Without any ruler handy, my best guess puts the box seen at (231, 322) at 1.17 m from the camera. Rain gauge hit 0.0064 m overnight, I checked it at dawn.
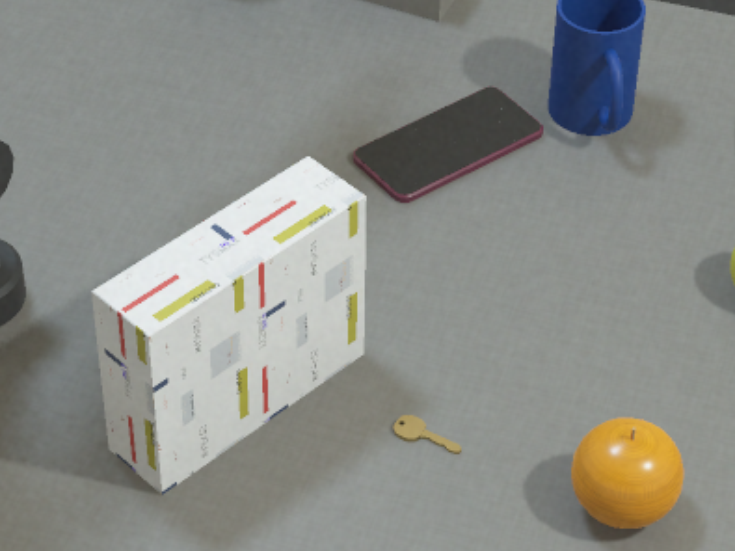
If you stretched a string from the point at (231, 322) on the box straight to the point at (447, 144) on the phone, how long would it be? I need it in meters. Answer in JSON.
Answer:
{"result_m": 0.36}
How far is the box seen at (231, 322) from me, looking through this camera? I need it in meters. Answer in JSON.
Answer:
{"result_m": 1.4}
